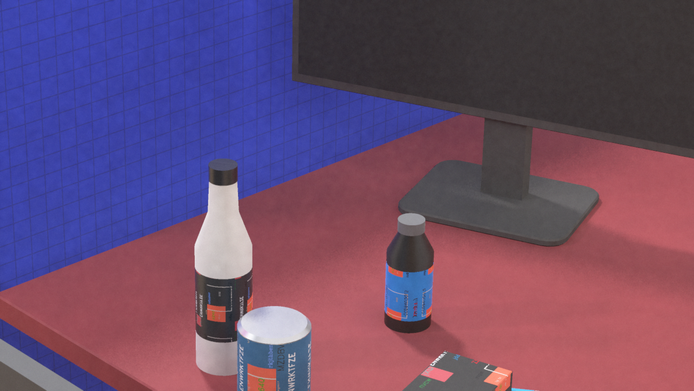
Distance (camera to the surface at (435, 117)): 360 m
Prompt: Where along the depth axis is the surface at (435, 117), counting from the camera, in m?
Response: That 360 m doesn't fit this picture. I'd estimate 2.86 m.

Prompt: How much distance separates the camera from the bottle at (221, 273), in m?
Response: Approx. 2.03 m.

